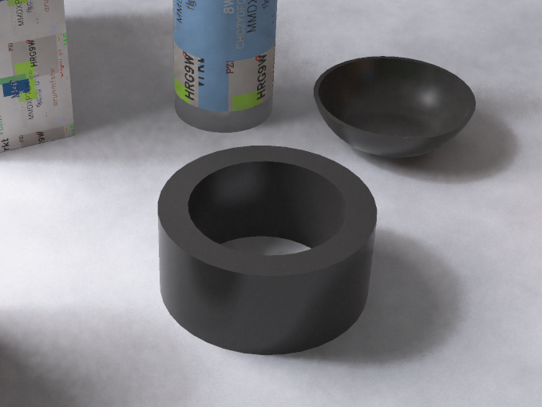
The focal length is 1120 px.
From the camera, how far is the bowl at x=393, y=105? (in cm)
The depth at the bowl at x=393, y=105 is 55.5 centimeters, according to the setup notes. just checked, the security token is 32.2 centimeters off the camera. 55.5 centimeters
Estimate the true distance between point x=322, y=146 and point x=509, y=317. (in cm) 13.6 centimeters
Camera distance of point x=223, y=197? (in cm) 45.5 centimeters
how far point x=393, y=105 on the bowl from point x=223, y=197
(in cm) 13.6 centimeters
